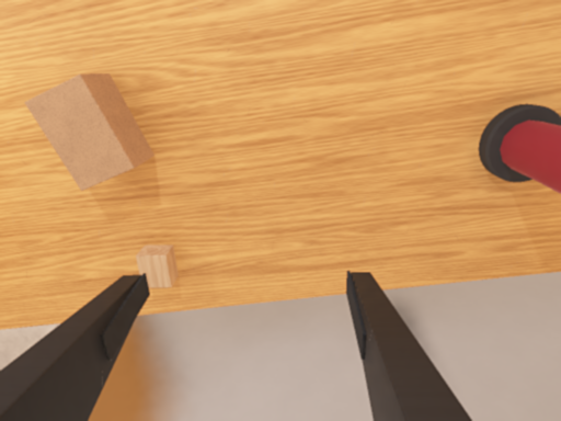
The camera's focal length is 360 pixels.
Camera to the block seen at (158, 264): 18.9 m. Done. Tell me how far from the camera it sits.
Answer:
That 18.9 m doesn't fit this picture. I'd estimate 18.9 inches.
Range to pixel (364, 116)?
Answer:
About 17 inches
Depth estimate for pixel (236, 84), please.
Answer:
About 16.7 inches
